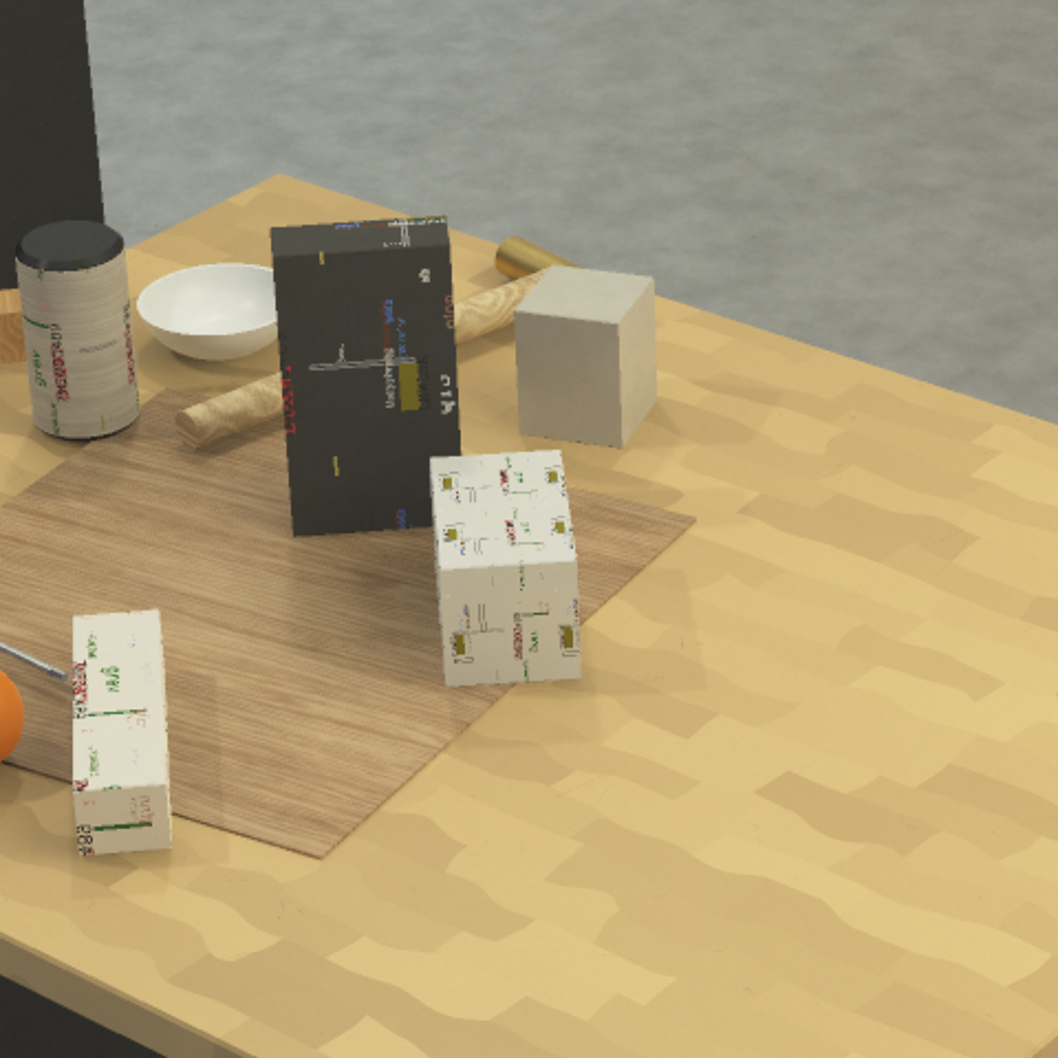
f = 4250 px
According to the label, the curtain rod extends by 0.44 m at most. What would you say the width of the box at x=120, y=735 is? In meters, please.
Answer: 0.05 m.
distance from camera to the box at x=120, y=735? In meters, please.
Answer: 2.22 m.
